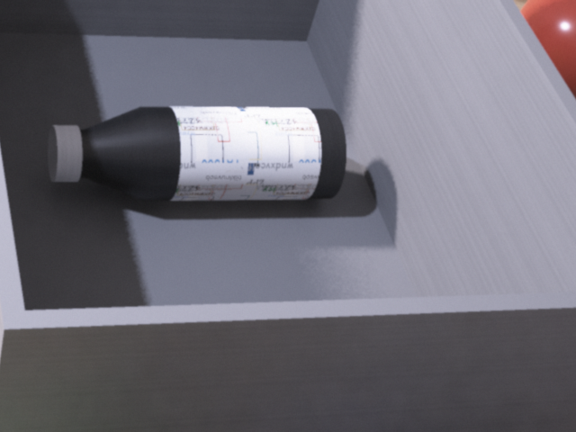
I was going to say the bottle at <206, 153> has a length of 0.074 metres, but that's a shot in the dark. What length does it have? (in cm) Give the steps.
Depth ≈ 67.9 cm
Edges: (48, 153), (346, 153)
Size in the image = 346 - 48 = 298 px
Focal length ≈ 1260 px
Physical size = depth * size in the image / focal length = 67.9 * 298 / 1260 = 16.1 cm
